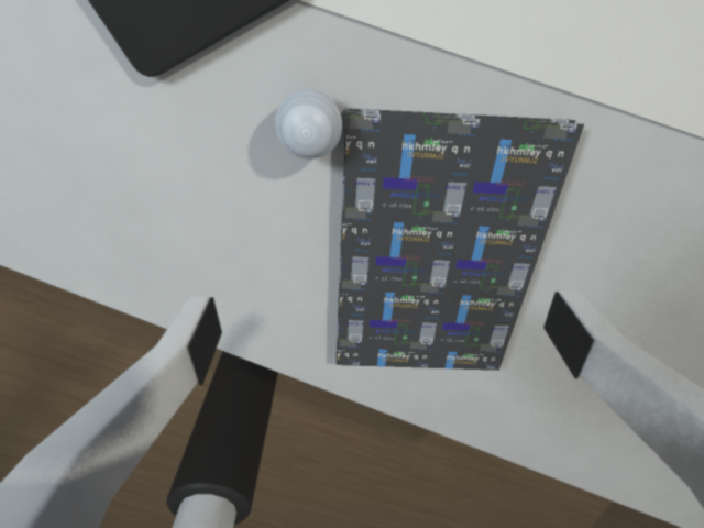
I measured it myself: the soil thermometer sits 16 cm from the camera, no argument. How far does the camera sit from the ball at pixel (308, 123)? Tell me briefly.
Close to 20 cm.
